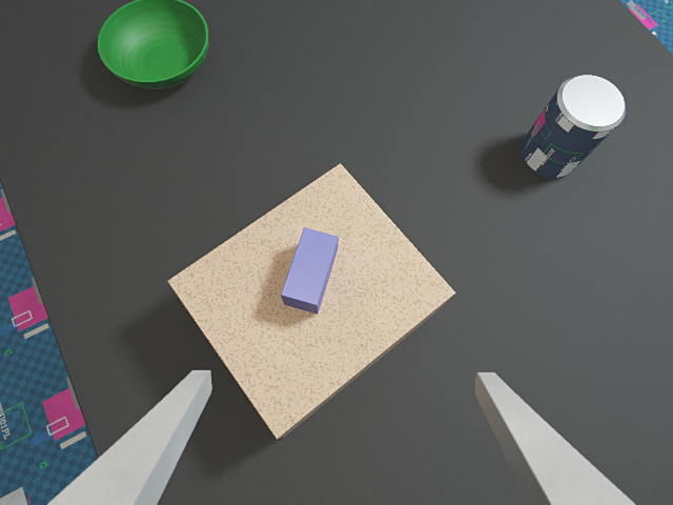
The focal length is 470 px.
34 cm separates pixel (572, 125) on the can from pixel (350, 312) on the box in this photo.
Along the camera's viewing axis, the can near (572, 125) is 54.2 cm out.
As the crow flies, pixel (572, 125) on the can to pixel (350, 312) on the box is 34 cm.
